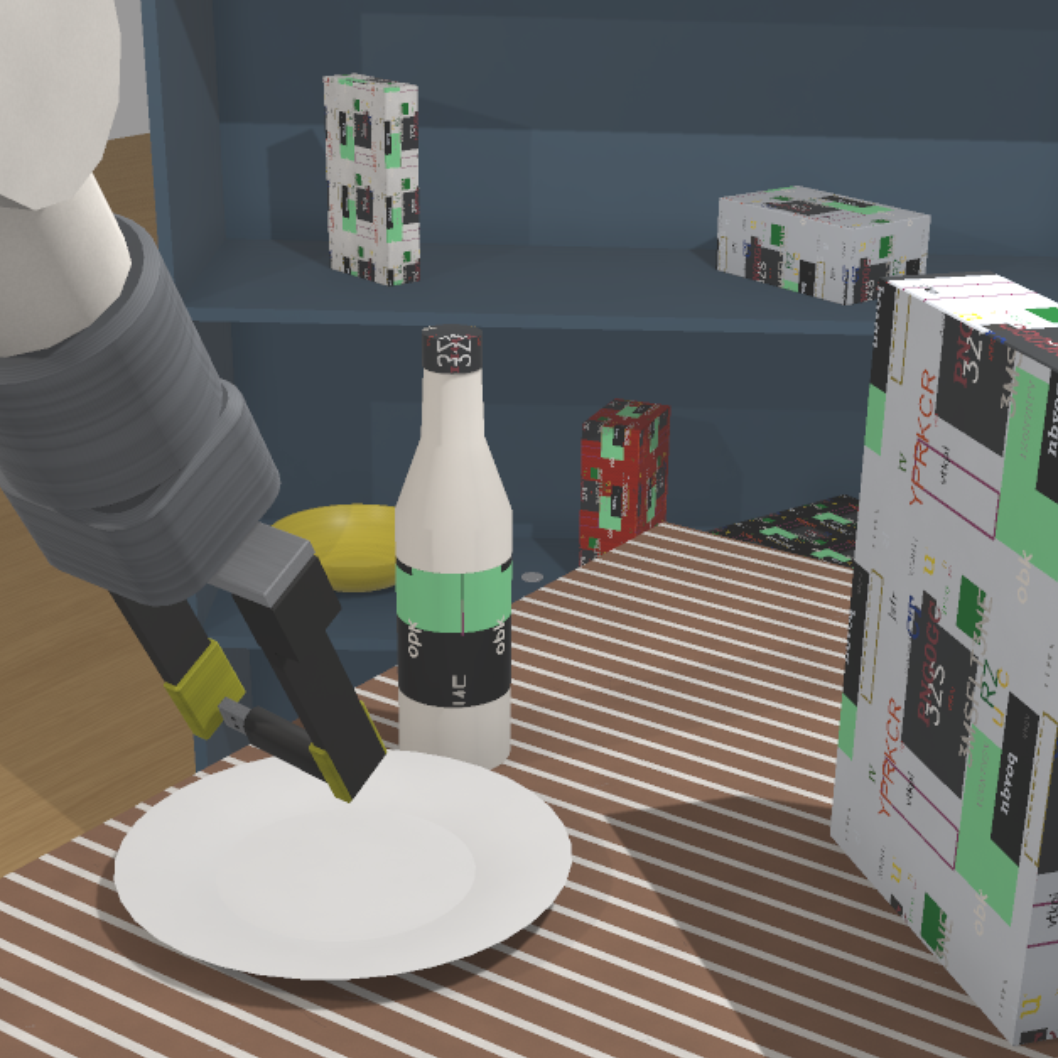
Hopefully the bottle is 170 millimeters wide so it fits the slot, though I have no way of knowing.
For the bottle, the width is 58 millimeters.
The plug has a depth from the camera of 622 millimeters.
